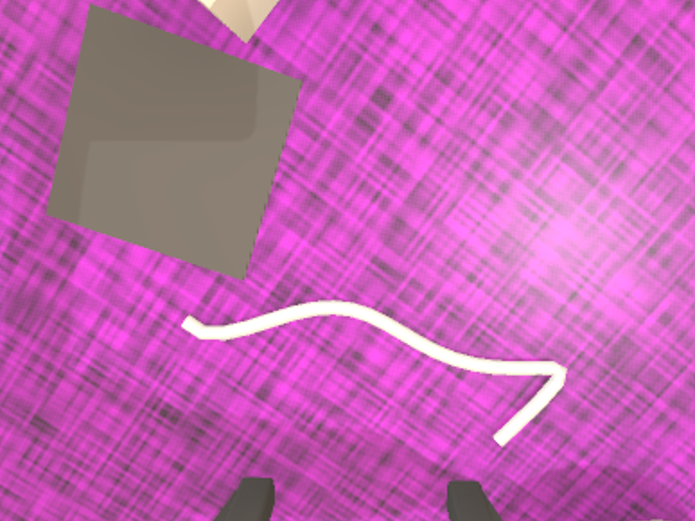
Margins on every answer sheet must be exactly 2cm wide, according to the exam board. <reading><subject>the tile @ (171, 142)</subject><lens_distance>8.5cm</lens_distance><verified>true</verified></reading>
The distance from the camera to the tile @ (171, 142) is 8.5cm.
